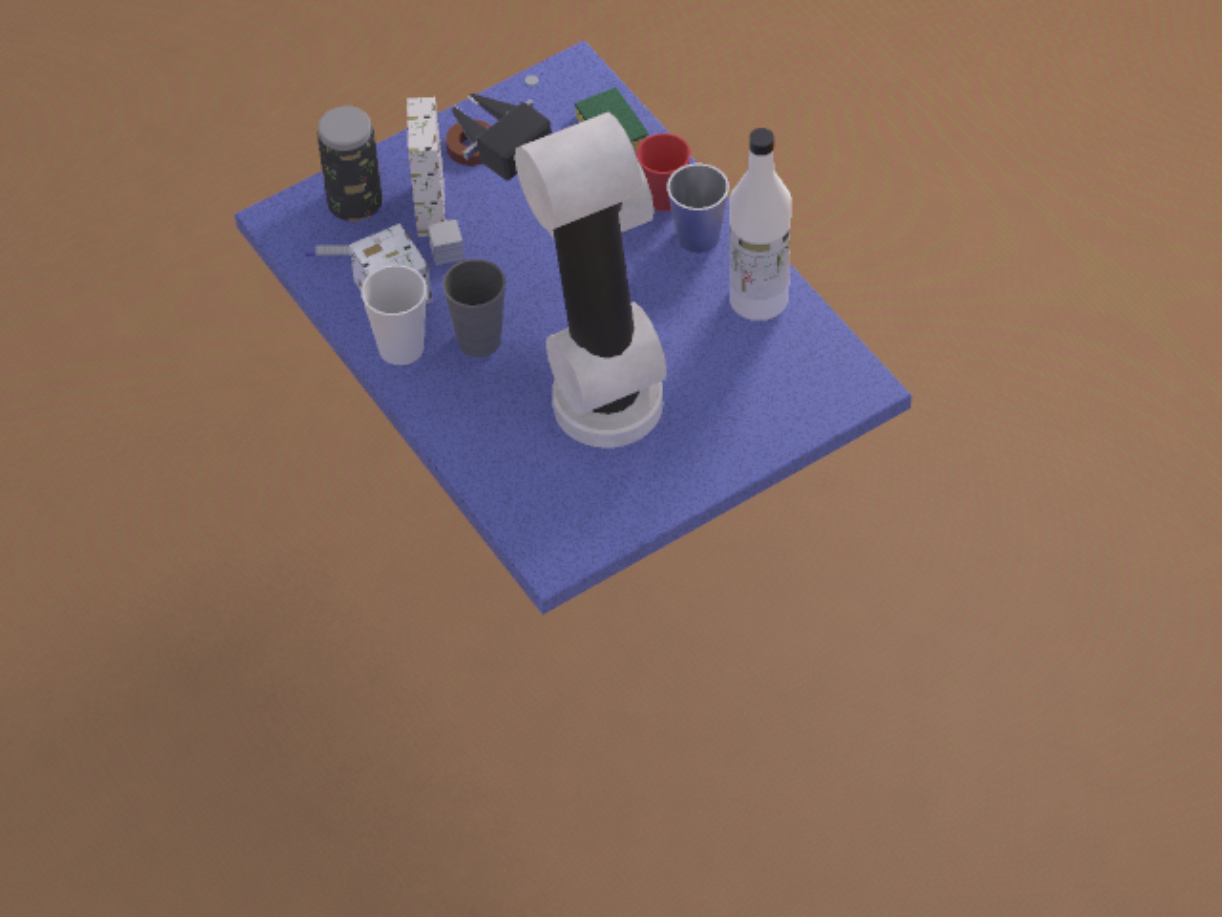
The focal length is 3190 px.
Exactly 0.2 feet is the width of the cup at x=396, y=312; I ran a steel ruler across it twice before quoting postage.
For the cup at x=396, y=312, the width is 0.2 feet.
